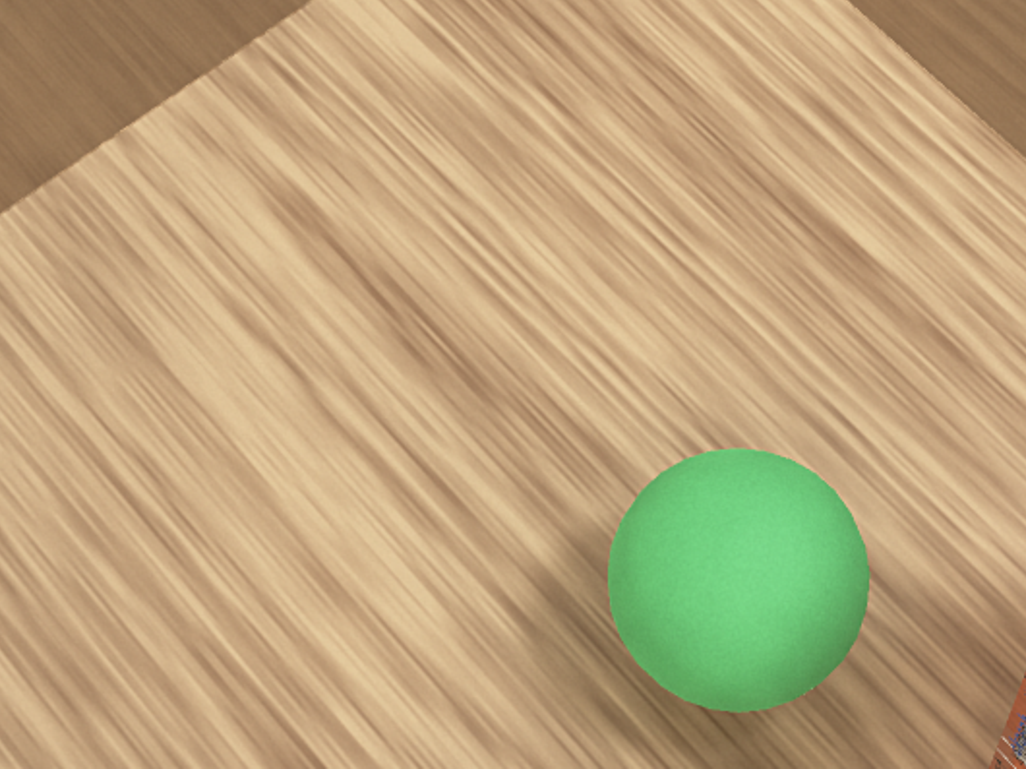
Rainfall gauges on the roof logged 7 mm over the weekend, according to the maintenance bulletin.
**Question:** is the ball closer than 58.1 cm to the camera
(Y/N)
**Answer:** Y

